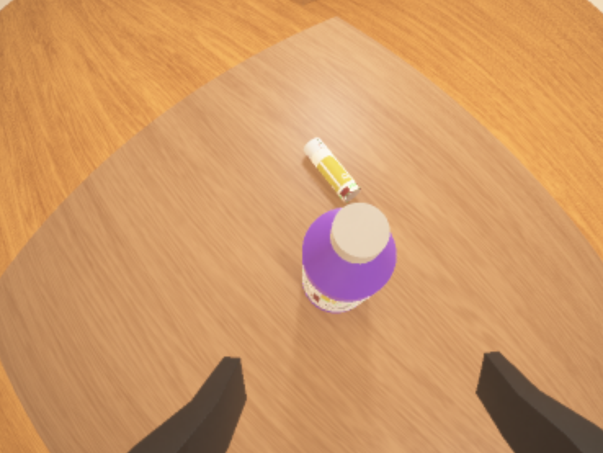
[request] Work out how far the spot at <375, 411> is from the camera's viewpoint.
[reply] 0.251 metres
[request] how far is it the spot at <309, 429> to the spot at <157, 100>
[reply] 1.366 metres
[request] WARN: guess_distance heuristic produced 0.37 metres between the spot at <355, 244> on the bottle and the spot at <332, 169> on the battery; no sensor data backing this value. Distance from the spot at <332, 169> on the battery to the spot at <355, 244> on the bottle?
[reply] 0.162 metres
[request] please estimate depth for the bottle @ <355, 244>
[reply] 0.162 metres
